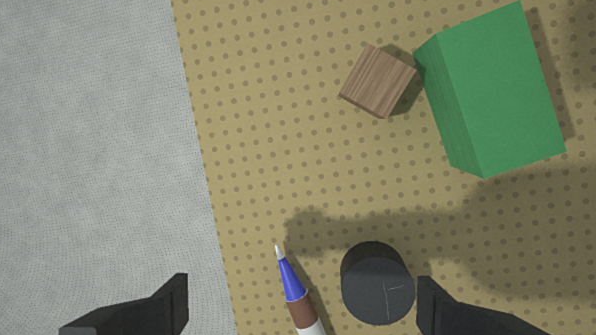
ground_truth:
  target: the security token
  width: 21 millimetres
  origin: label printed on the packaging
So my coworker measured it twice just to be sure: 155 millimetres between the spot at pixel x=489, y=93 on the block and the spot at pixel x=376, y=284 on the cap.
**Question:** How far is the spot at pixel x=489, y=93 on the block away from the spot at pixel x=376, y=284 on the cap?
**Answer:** Straight line: 155 millimetres.

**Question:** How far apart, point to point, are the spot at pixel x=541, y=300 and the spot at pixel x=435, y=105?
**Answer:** Straight line: 187 millimetres.

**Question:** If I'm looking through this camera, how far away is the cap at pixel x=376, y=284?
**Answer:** Depth: 255 millimetres.

